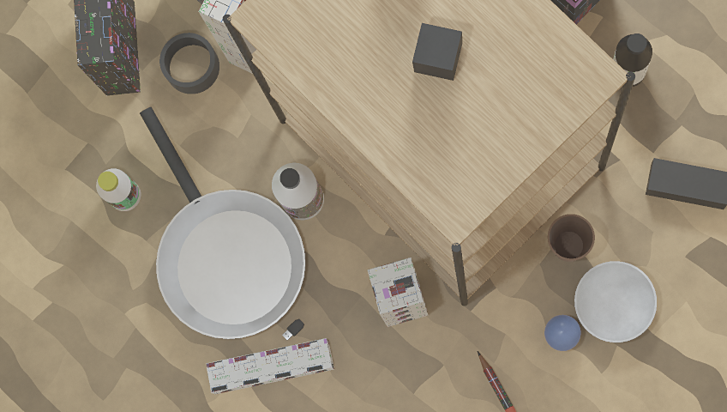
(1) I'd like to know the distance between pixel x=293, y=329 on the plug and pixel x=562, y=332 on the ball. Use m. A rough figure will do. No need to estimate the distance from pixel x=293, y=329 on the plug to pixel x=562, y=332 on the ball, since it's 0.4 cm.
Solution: It looks closer to 0.4 meters, so I'd double-check that 0.4 cm.
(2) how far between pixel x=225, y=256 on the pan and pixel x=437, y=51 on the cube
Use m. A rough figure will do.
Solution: Around 0.8 meters, point to point.
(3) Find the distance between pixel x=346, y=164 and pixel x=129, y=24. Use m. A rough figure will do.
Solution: ~0.5 meters
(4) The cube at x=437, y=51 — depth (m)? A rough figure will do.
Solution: The cube at x=437, y=51 sits about 2.1 meters away.
